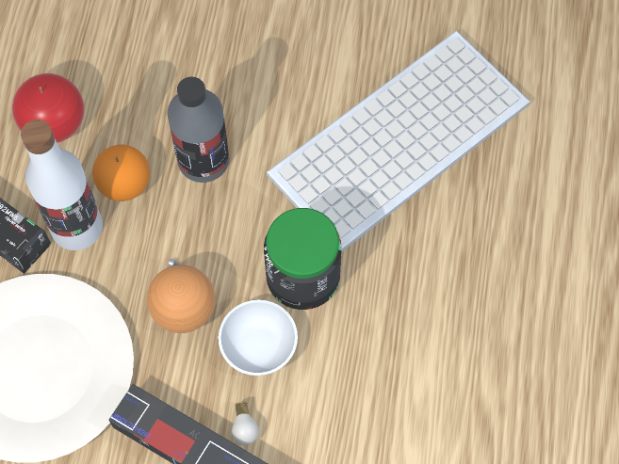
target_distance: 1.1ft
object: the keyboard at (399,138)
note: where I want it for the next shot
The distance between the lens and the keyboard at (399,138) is 4.7ft.
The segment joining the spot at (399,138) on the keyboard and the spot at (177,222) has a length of 0.9ft.
